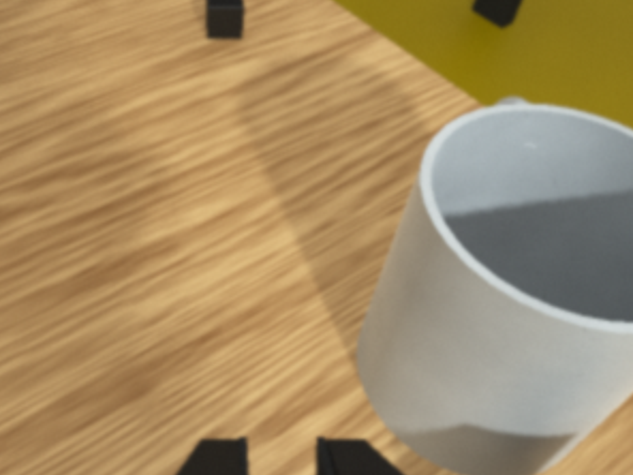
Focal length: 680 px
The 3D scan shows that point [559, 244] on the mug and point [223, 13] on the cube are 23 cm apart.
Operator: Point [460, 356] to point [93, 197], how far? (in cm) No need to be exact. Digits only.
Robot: 19
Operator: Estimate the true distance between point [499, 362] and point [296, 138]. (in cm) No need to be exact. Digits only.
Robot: 19
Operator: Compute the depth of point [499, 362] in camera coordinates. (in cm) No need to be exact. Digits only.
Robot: 20
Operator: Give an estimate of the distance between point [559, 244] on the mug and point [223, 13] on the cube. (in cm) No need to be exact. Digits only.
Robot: 23
